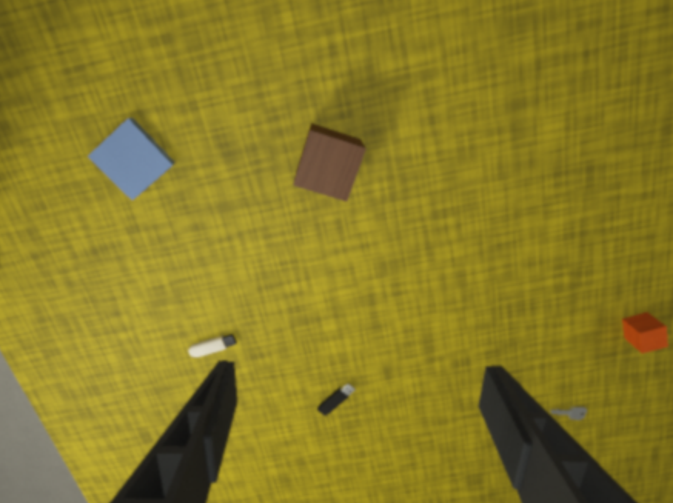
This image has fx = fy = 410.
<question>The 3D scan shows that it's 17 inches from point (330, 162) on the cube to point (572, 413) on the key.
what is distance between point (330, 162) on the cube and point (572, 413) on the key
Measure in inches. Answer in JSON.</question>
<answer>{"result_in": 17}</answer>
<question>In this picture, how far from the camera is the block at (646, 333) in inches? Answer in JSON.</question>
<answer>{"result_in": 17.7}</answer>
